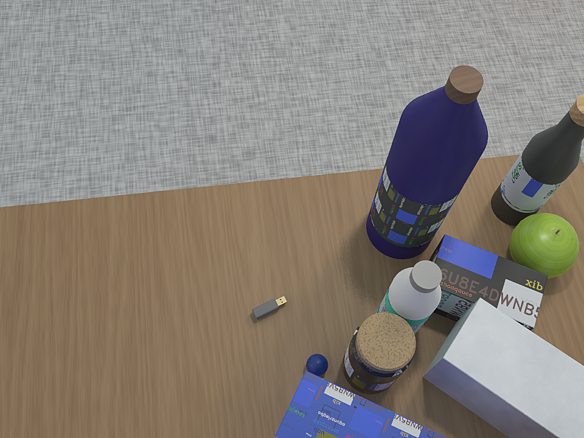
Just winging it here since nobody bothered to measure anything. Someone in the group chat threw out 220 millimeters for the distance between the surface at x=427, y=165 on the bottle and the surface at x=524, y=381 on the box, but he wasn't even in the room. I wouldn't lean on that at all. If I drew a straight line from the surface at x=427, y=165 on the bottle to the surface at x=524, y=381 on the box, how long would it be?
250 millimeters
